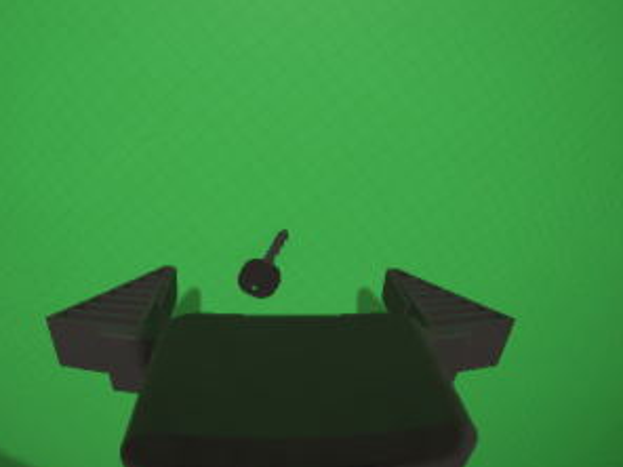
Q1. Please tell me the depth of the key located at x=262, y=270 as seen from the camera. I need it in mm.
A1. 199

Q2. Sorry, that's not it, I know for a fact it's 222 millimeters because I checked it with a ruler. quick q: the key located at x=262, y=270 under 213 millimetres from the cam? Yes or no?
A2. No

